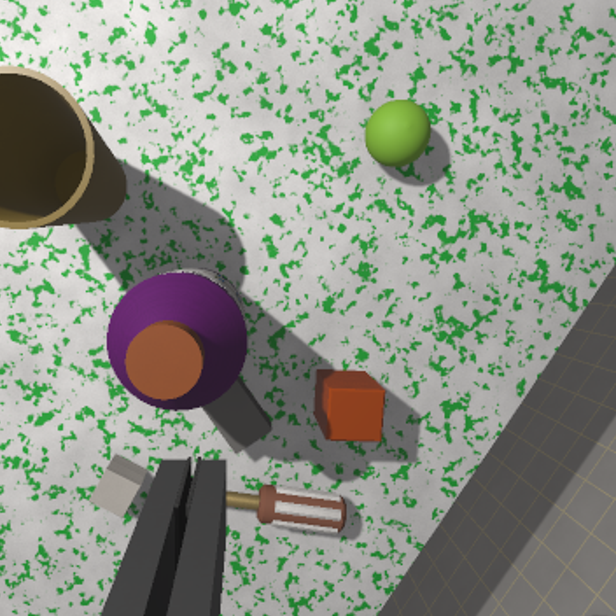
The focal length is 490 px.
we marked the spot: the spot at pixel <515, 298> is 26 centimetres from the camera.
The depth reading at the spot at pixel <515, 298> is 26 centimetres.
